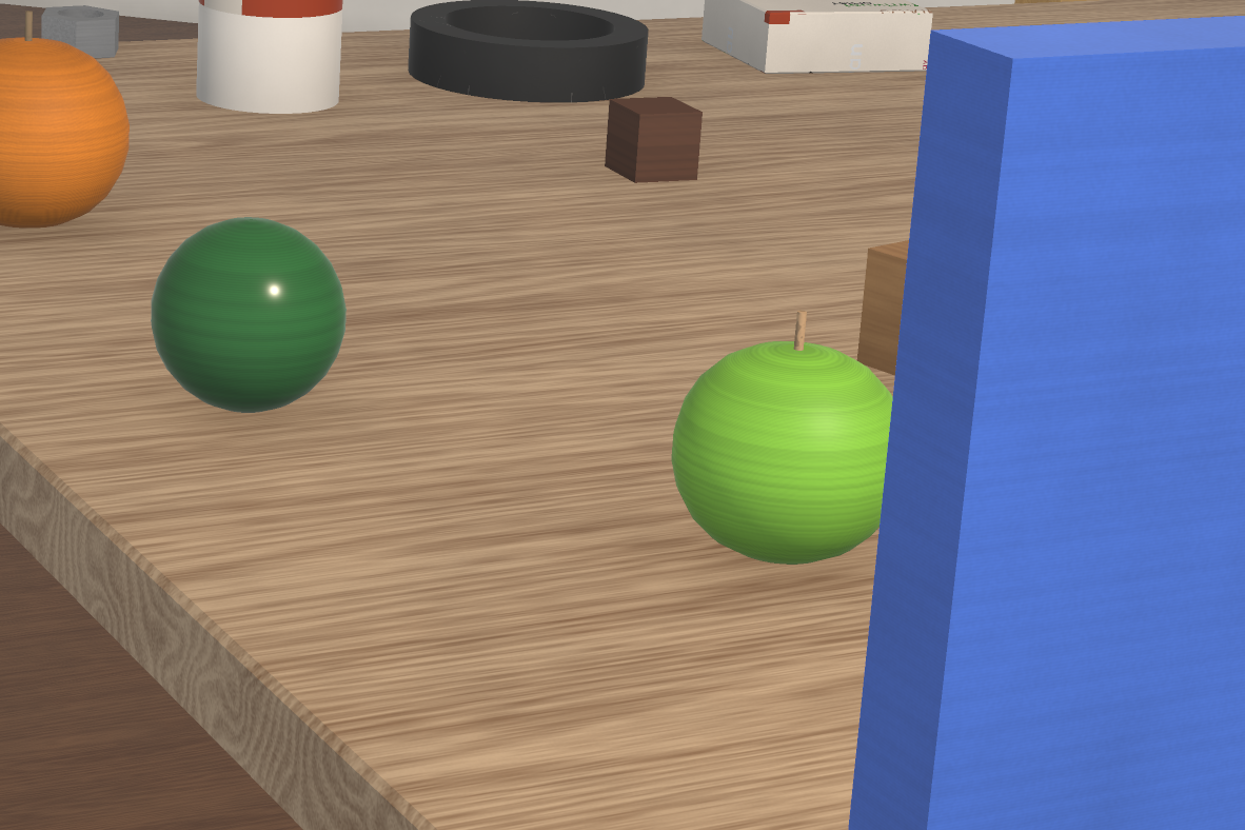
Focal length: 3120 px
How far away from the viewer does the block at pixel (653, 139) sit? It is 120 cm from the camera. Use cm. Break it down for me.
Depth ≈ 120.0 cm (given)
There's nothing to calculate: the depth is 120.0 cm.
